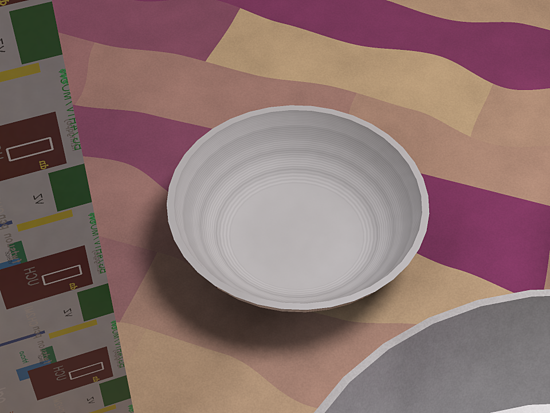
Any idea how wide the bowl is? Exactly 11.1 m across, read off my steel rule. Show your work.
11.1 m can't be right, so I'll go by the picture.
Distance from the camera ≈ 45.9 cm
Edges: (167, 208), (428, 208)
Apparent size = 428 − 167 = 261 px
Focal length ≈ 1080 px
Actual size = distance from the camera × apparent size / focal length = 45.9 × 261 / 1080 = 11.1 cm
